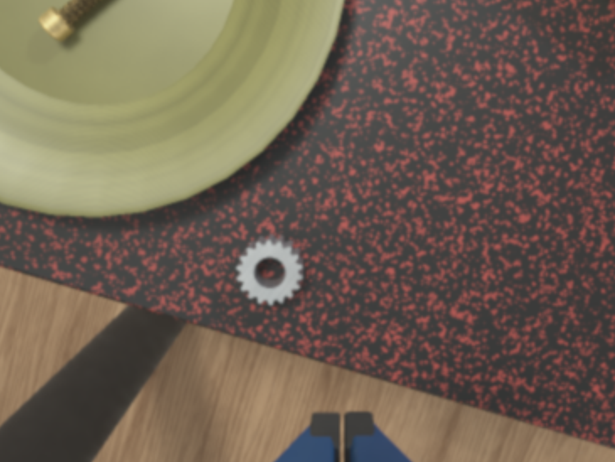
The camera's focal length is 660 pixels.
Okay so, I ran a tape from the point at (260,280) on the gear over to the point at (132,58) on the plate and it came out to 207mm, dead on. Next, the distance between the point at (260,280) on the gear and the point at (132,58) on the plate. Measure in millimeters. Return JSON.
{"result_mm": 207}
